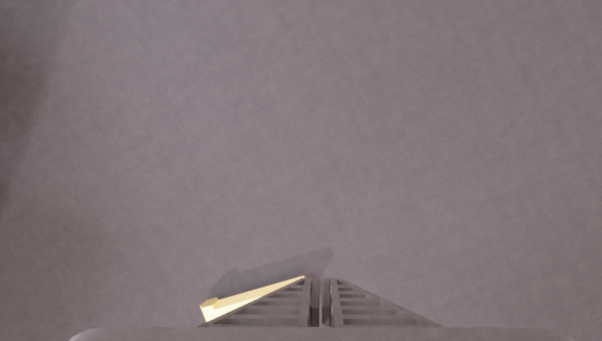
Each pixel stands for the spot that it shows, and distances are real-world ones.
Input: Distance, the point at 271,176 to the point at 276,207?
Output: 0.5 in
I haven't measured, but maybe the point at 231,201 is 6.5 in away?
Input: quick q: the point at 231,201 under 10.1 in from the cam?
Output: Yes
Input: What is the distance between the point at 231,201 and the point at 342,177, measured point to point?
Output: 1.8 in
